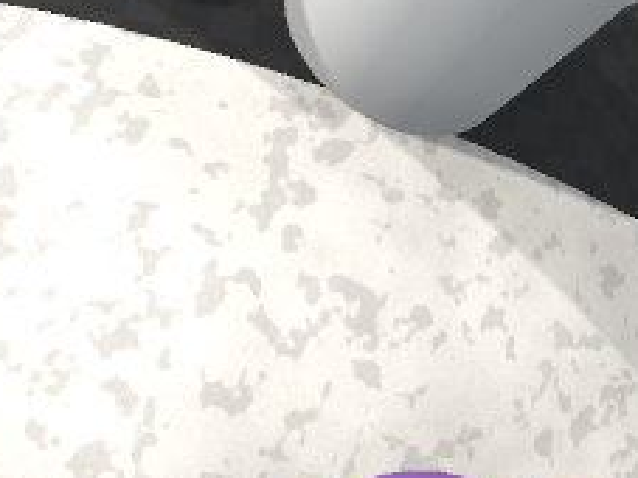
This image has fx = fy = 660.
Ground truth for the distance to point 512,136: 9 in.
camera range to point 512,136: 9 in.
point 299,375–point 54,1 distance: 5.5 in.
